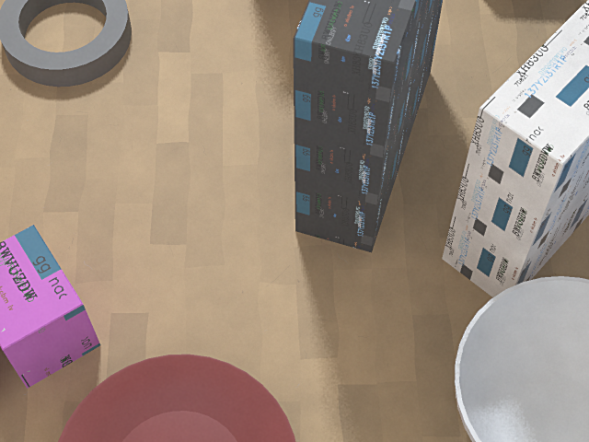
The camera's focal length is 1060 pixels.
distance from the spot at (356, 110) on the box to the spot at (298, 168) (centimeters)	9.7
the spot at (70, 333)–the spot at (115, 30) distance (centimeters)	29.1
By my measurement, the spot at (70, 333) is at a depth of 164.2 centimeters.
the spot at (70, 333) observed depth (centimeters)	164.2
